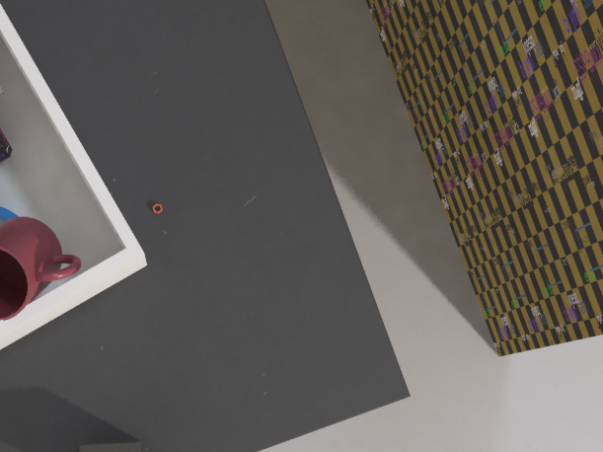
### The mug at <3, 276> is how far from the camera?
225 cm.

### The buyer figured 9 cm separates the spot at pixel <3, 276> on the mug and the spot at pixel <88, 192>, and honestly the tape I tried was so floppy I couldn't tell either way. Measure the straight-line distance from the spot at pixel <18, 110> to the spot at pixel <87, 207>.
13 cm.

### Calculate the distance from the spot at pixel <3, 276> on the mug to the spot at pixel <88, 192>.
15 cm.

